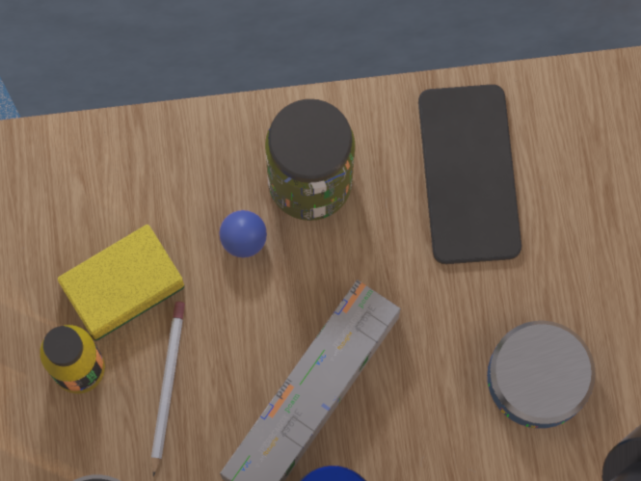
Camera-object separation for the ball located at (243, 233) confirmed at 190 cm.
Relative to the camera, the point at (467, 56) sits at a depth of 273 cm.
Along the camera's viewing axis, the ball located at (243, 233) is 190 cm out.
